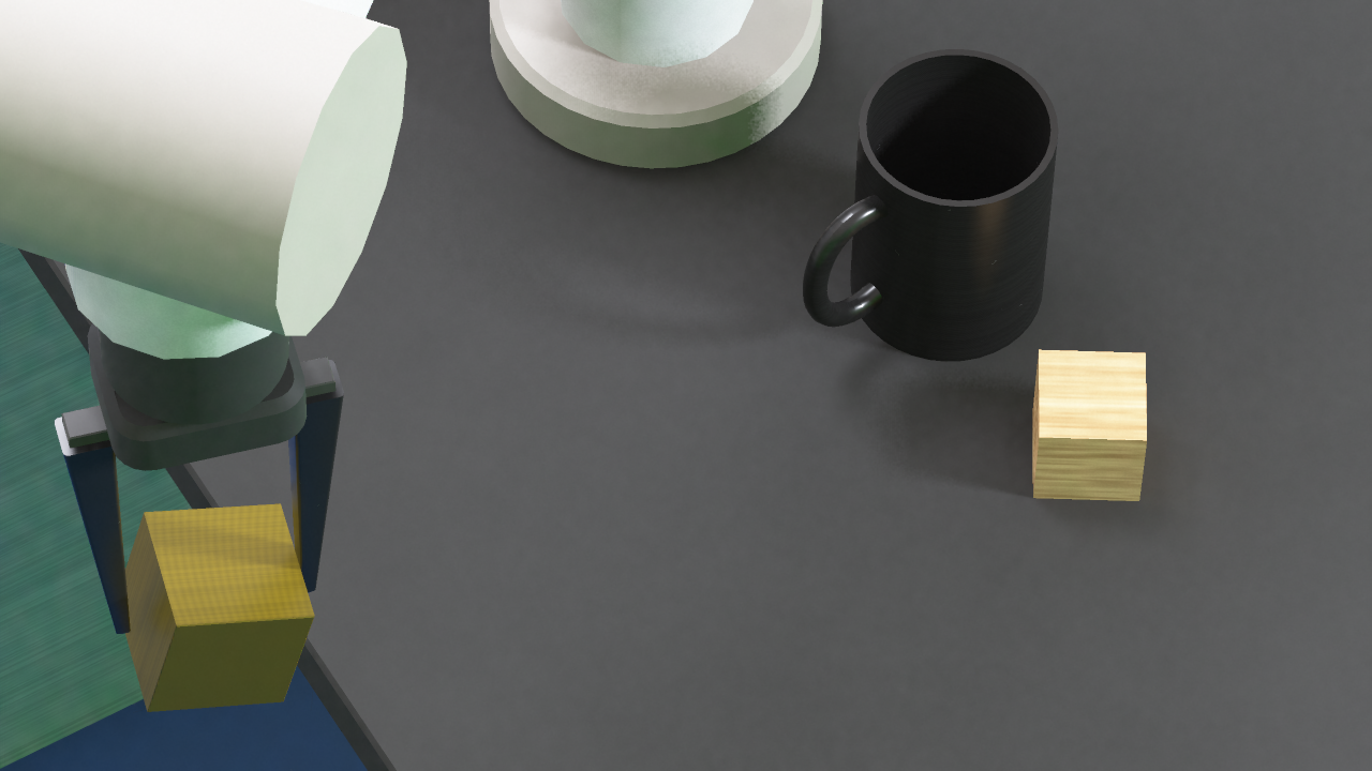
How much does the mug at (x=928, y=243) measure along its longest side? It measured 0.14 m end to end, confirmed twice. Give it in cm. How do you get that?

Actual size = 14.0 cm (from the question)
There's nothing to calculate: the length is 14.0 cm.
